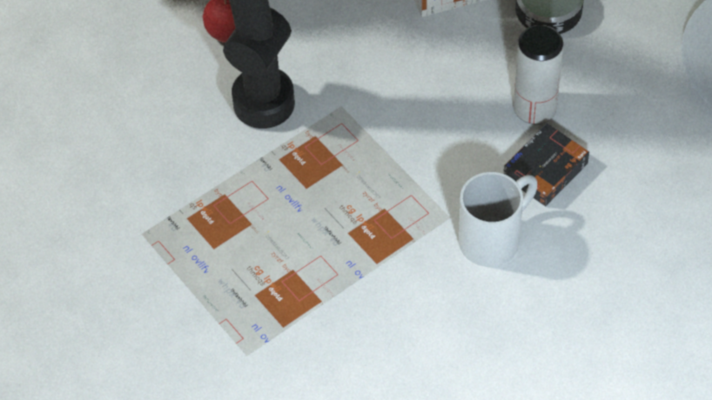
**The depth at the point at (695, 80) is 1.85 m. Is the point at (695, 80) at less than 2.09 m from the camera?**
yep

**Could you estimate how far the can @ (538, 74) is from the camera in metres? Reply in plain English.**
The camera sees the can @ (538, 74) at a depth of 1.77 m.

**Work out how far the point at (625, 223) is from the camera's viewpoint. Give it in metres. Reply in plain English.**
Along the camera's viewing axis, the point at (625, 223) is 1.78 m out.

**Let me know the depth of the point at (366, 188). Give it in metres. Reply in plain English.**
Seen from the camera, the point at (366, 188) lies at a depth of 1.81 m.

